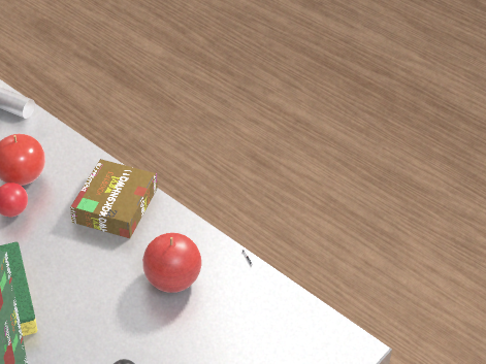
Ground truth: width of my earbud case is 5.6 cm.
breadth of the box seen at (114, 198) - 7.9 cm
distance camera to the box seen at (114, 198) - 116.7 cm
